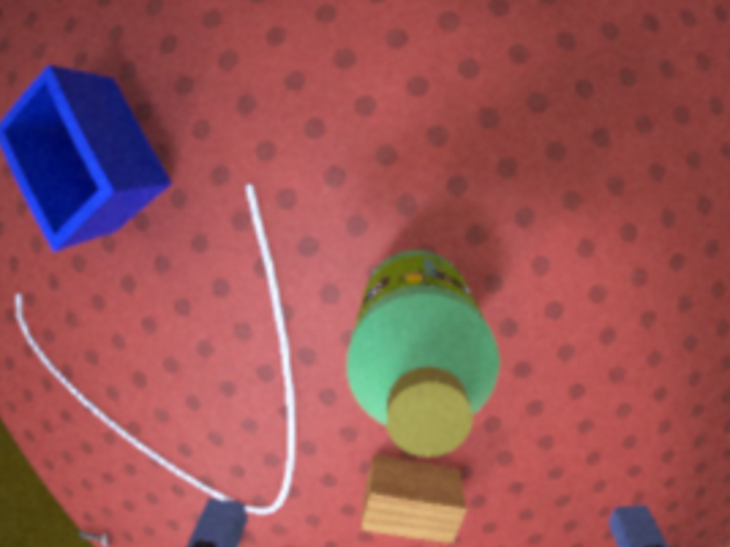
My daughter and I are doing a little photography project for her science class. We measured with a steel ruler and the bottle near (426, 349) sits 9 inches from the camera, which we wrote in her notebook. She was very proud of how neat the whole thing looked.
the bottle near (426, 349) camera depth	9 inches
